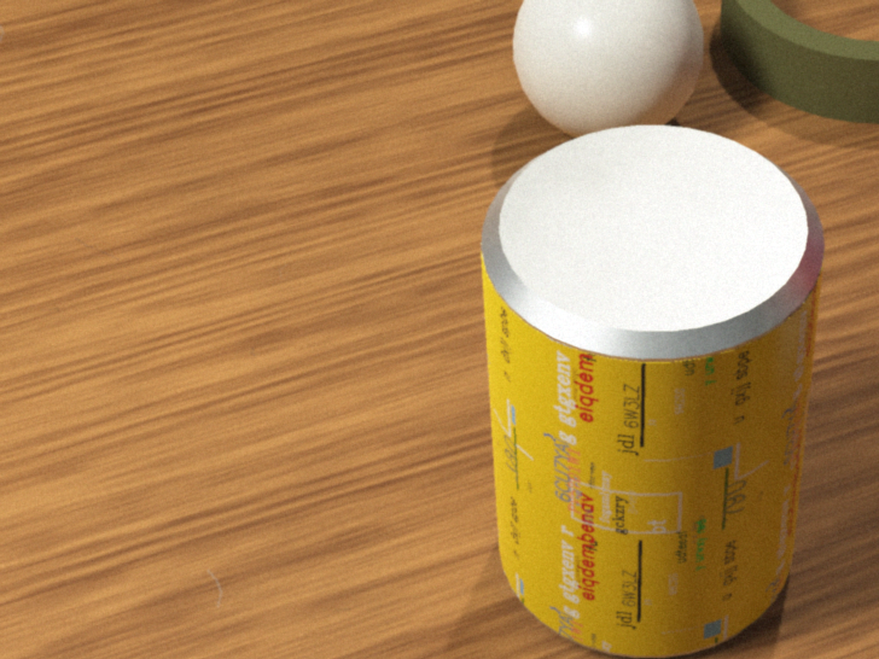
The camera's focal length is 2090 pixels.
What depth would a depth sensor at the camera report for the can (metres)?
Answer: The can sits about 0.431 m away.
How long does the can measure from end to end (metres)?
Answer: Roughly 0.126 m at its longest.
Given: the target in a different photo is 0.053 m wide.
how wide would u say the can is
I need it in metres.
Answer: My estimate is 0.071 m.
